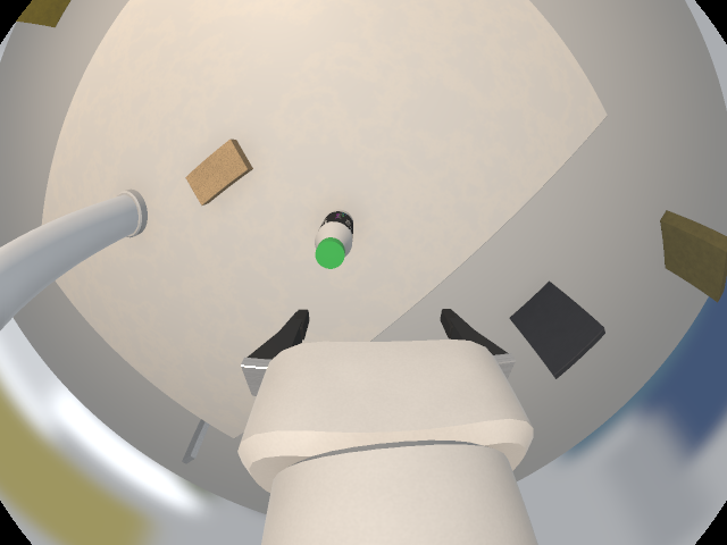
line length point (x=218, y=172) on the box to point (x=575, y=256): 65 inches
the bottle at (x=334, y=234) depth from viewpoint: 11 inches
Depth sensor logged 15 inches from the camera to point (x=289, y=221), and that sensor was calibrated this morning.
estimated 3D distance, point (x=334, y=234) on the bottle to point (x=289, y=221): 5 inches
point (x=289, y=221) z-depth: 15 inches
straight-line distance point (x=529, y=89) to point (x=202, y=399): 38 inches
